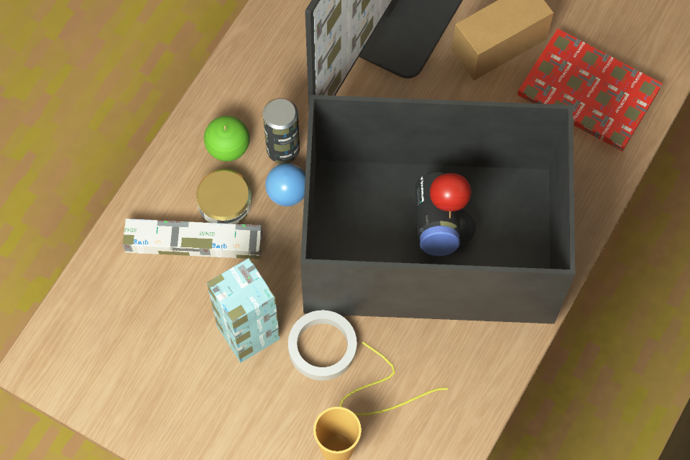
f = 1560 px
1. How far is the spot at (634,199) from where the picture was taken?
333 cm.
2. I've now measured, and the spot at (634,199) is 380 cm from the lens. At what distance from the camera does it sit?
380 cm.
